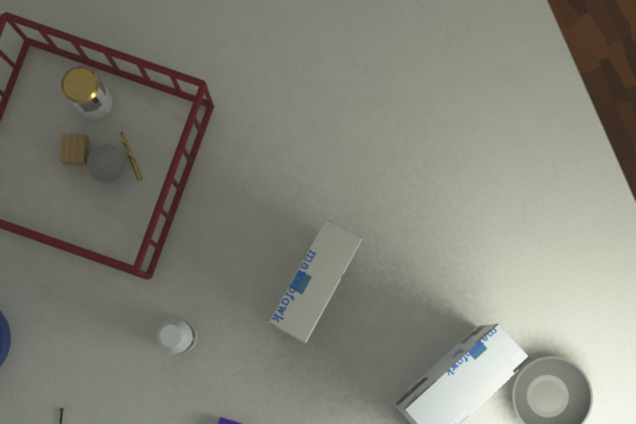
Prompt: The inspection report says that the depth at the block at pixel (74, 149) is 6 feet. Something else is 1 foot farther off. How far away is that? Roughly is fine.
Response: 7 feet

